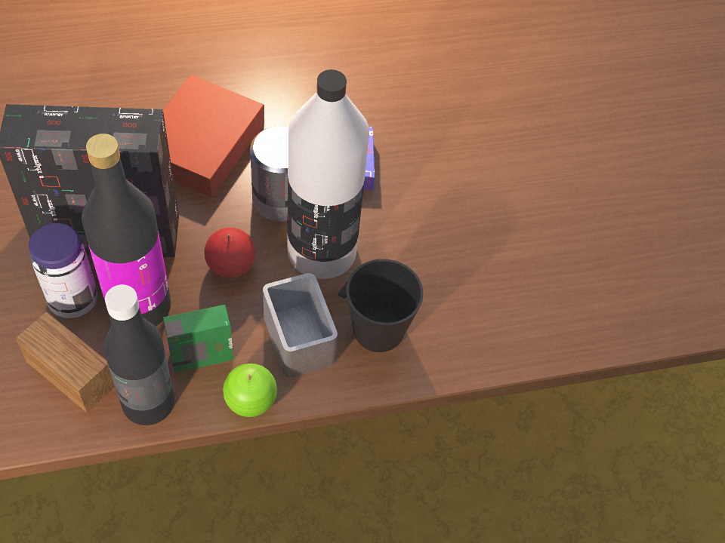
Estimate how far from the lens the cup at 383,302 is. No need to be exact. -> Approximately 124 centimetres.
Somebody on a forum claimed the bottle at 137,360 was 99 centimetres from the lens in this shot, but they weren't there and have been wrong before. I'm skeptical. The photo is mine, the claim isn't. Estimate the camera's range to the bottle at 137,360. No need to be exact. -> Maybe 102 centimetres.
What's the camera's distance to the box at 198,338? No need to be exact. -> Depth: 113 centimetres.
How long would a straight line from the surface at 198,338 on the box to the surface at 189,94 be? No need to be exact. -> Roughly 39 centimetres.
